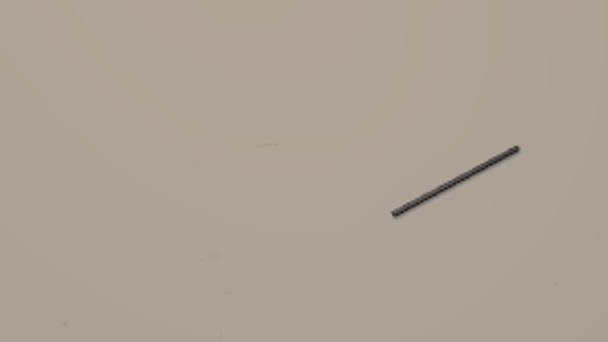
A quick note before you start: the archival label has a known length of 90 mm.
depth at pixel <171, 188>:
398 mm
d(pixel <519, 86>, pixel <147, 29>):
229 mm
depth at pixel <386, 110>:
393 mm
